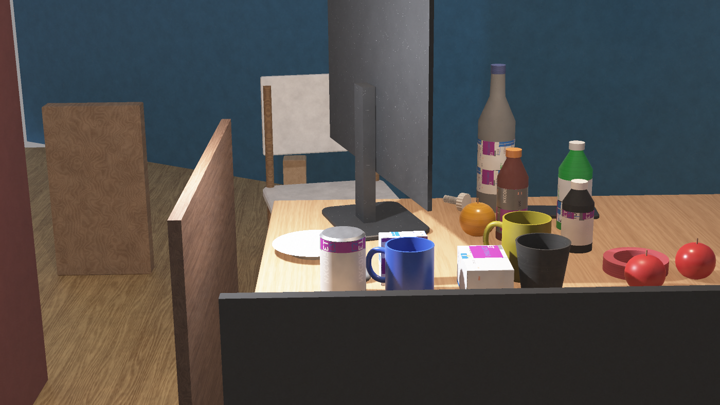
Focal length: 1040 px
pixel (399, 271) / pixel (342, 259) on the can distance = 0.09 m.
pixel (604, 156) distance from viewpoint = 4.43 m.
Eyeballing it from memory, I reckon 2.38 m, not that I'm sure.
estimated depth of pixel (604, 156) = 4.43 m.
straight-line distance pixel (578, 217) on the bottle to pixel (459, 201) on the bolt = 0.33 m.
